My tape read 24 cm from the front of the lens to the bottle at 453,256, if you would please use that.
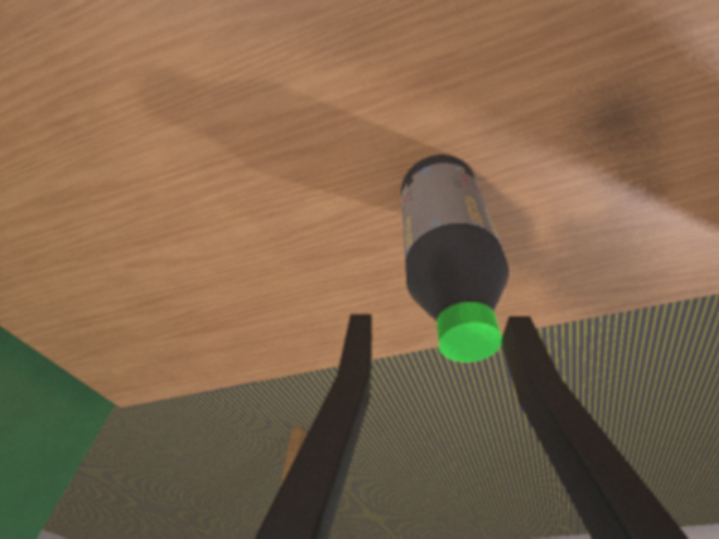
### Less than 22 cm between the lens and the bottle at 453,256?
no

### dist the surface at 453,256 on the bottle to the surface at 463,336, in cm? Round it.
5 cm

